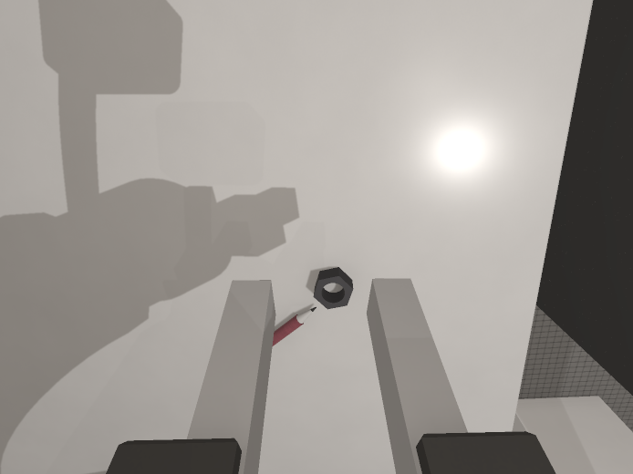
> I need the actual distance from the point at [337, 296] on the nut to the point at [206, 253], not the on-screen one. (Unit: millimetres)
about 103 mm
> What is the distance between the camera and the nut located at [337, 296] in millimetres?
about 219 mm
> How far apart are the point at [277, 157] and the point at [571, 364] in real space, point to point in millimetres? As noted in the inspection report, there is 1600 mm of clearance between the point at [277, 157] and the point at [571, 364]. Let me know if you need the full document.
1600 mm
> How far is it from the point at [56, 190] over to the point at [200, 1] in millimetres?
about 162 mm
